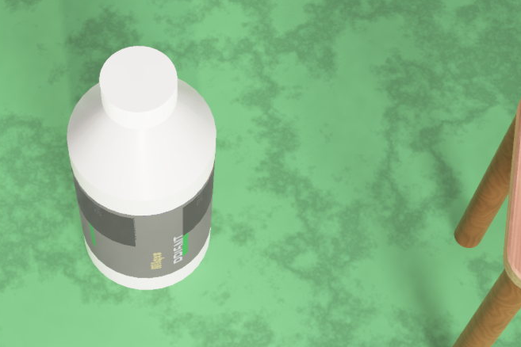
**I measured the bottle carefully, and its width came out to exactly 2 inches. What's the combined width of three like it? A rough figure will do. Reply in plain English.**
That comes to 6 inches.

